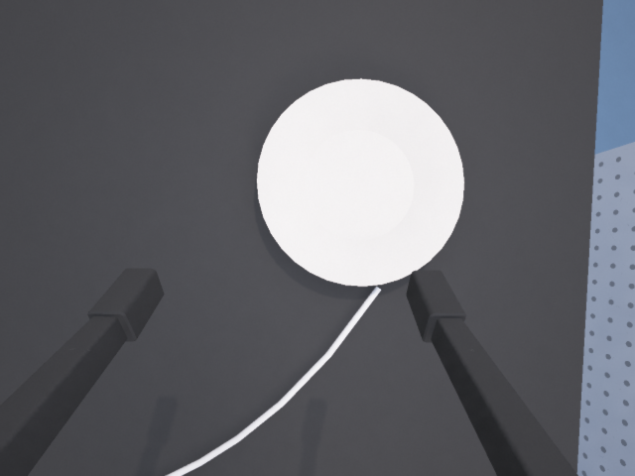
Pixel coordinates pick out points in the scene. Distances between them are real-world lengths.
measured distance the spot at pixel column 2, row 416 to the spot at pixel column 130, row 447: 193mm
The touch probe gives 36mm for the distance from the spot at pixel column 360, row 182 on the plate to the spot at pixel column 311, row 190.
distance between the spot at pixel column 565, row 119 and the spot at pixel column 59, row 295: 388mm
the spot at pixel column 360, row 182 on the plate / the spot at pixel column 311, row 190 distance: 36mm
